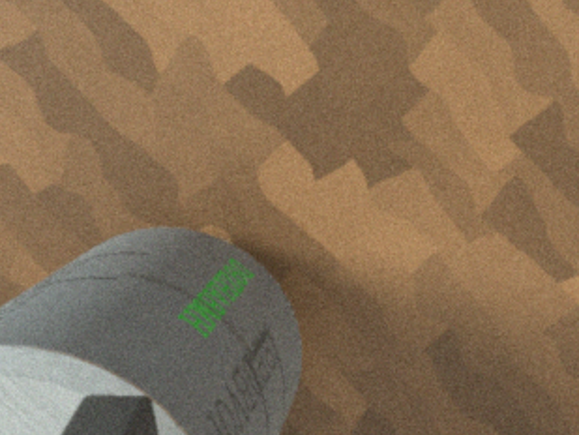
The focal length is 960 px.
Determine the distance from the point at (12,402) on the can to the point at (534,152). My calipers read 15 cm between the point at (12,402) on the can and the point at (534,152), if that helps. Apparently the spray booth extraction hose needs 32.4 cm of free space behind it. 15 cm
